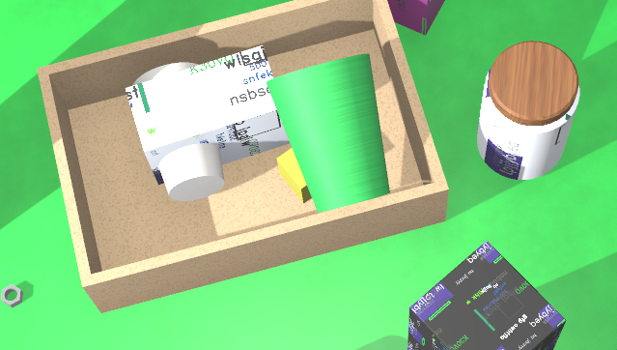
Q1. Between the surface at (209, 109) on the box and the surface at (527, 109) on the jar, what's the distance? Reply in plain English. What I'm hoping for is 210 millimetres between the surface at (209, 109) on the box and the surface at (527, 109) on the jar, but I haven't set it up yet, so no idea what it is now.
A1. The Euclidean distance from the surface at (209, 109) on the box to the surface at (527, 109) on the jar measures 258 millimetres.

